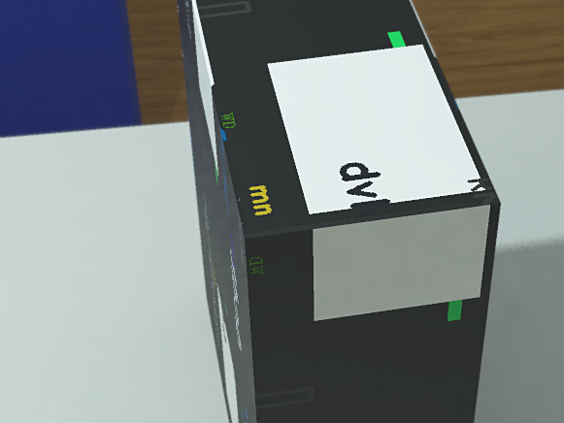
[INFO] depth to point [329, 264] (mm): 293
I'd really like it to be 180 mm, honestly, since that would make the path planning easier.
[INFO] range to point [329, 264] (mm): 293
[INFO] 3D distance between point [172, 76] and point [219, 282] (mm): 1744
